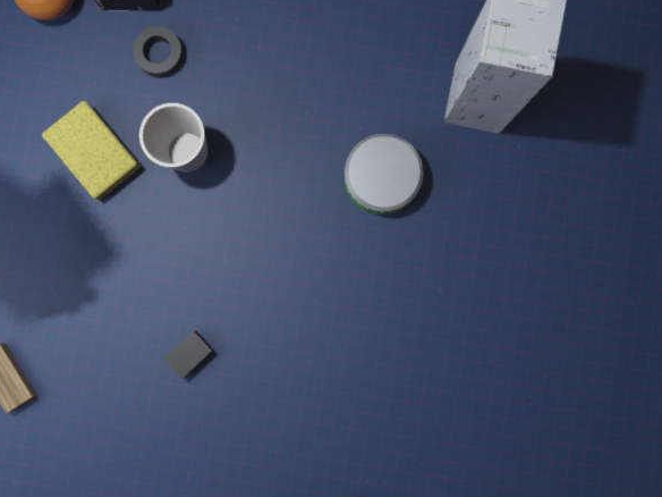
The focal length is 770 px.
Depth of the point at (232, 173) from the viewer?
I'd say 34.3 inches.
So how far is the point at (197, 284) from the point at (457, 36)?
Just about 16 inches.
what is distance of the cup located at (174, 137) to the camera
The depth is 34.2 inches.
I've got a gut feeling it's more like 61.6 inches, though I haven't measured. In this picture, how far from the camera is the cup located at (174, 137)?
The camera is 34.2 inches from the cup located at (174, 137).
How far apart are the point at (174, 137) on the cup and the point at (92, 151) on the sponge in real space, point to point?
About 3.5 inches apart.
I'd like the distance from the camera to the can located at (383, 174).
Maybe 32.9 inches.
